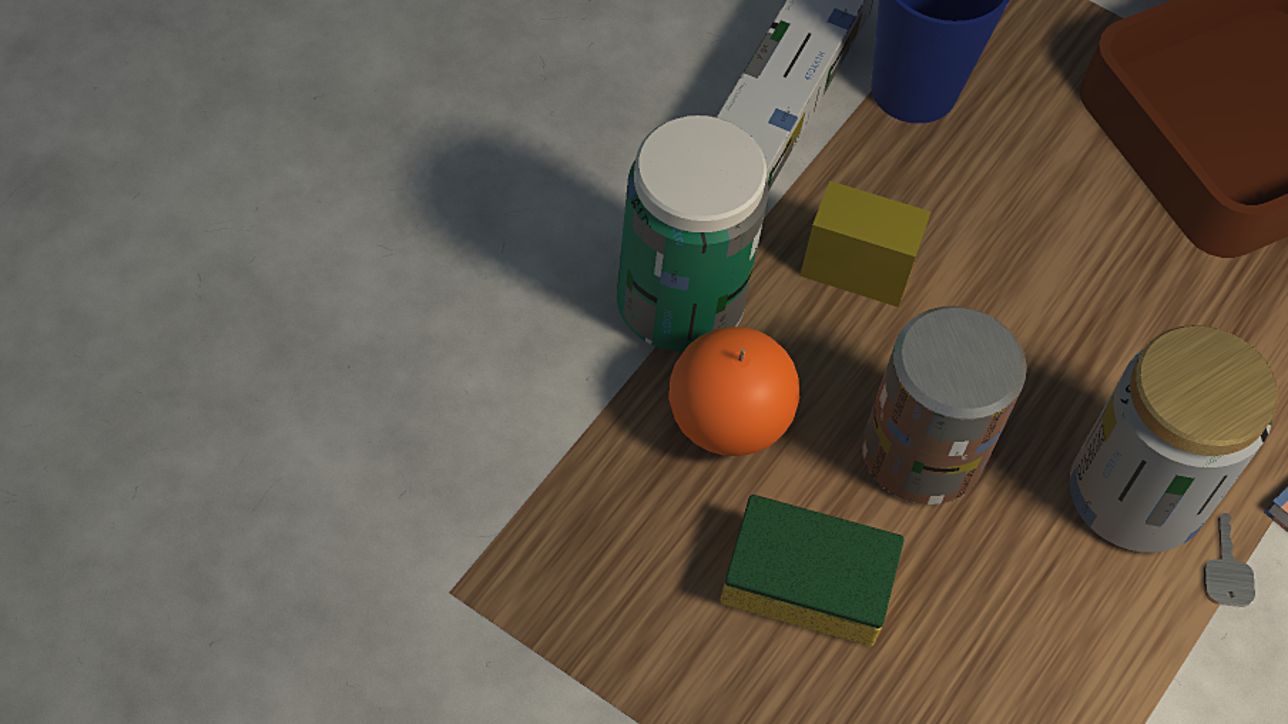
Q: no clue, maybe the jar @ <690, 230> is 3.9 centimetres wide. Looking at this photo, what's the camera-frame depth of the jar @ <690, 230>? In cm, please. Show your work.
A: True span: about 7.8 cm
Opposite edges: (624, 220), (757, 246)
Span in pixels = sqrt((757 - 624)^2 + (246 - 220)^2) = 136 px
Focal length: about 1890 px
Depth = focal length * true span / span in pixels = 1890 * 7.8 / 136 = 108.4 cm
